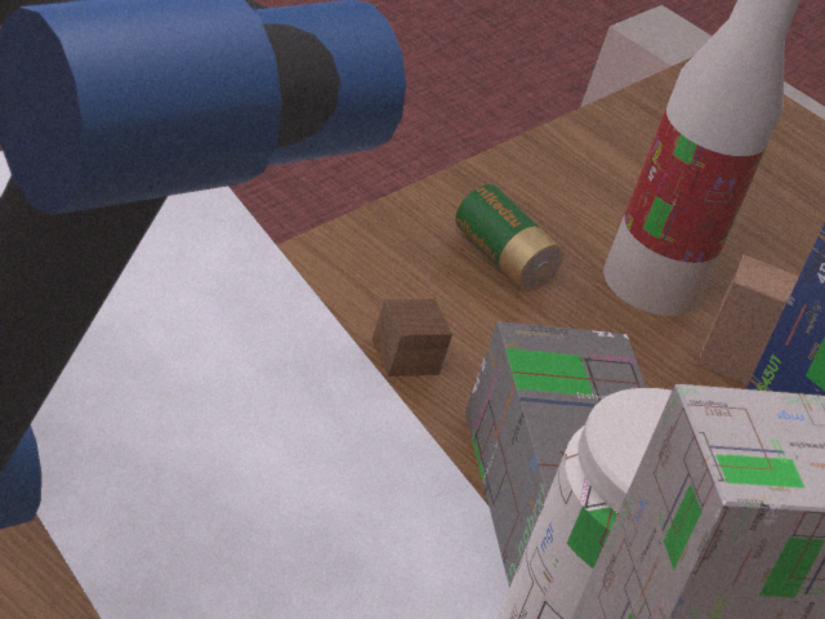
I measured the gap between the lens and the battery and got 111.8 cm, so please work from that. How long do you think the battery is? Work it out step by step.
Depth = 111.8 cm (given)
Edges: (468, 195), (551, 278)
Size in pixels = sqrt((551 - 468)^2 + (278 - 195)^2) = 117 px
Focal length: about 1940 px
Physical size = depth * size in pixels / focal length = 111.8 * 117 / 1940 = 6.7 cm
